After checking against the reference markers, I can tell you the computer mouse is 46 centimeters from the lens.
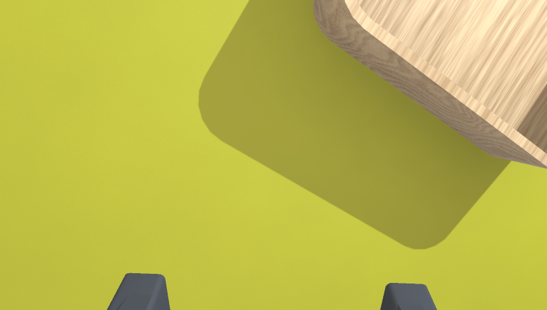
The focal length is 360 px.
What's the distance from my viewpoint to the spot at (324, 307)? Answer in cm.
16 cm from the camera.
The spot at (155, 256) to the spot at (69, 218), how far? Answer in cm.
3.5 cm or so.
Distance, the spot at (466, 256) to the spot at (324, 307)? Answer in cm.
Somewhere around 7.3 cm.
